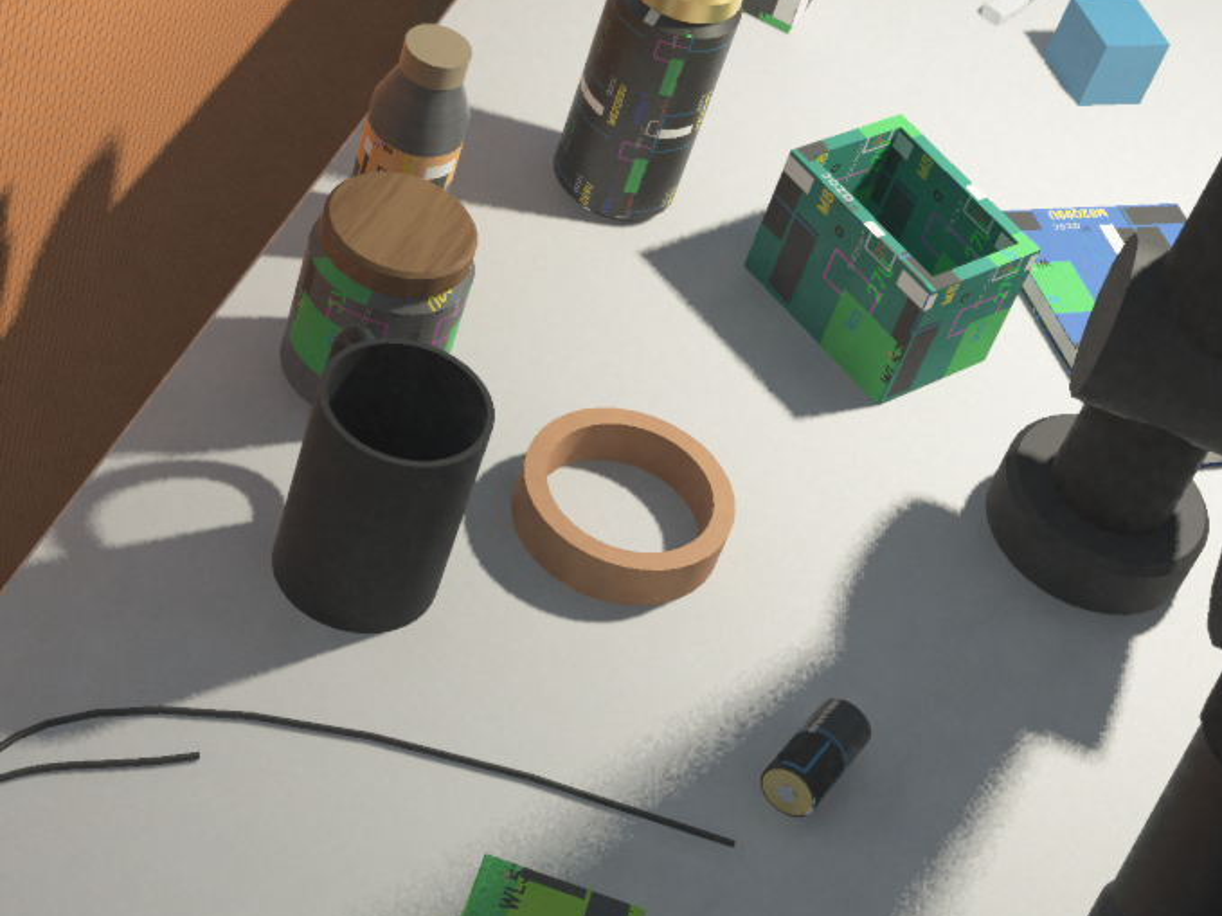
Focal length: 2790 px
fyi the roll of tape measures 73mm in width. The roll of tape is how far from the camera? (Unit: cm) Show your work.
Actual size = 7.3 cm (as stated)
Endpoints: (521, 463), (720, 548)
Apparent size = √((720 - 521)² + (548 - 463)²) = 216 px
Distance from the camera = focal length · actual size / apparent size = 2790 · 7.3 / 216 = 94.3 cm
